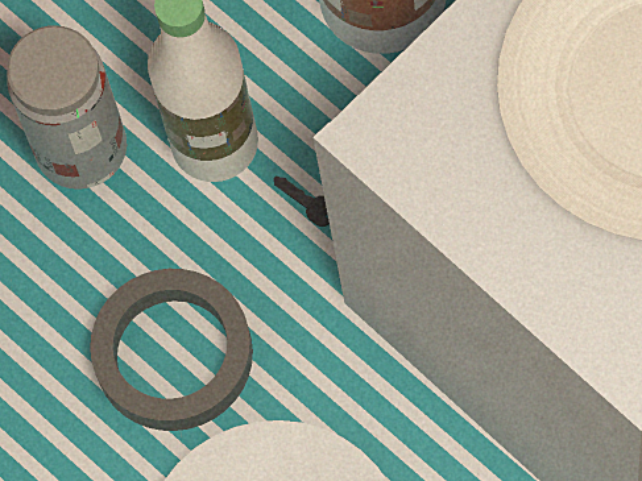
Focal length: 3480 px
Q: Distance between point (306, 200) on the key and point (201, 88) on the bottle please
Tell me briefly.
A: Just about 0.16 m.
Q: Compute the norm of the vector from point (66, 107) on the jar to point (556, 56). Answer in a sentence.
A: The distance is about 0.36 m.
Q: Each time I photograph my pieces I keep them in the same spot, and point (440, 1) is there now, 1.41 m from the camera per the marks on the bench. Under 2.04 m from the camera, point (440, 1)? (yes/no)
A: Yes.
